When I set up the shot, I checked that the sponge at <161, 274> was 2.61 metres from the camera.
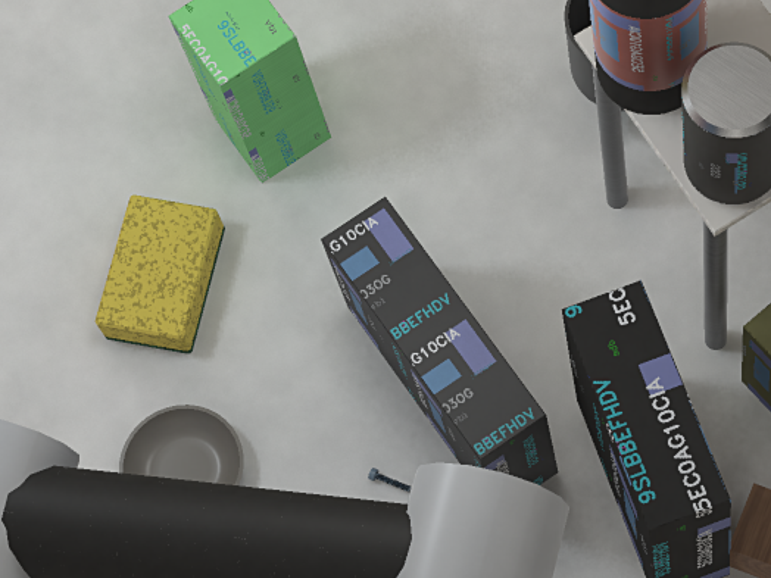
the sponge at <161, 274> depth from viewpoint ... 2.61 metres
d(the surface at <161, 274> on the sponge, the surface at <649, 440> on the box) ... 0.59 metres
